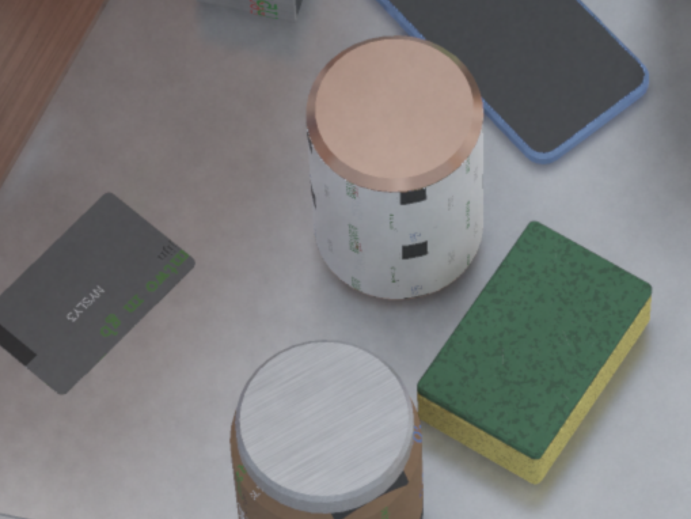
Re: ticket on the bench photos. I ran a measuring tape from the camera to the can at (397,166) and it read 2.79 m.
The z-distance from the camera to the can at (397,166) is 2.79 m.
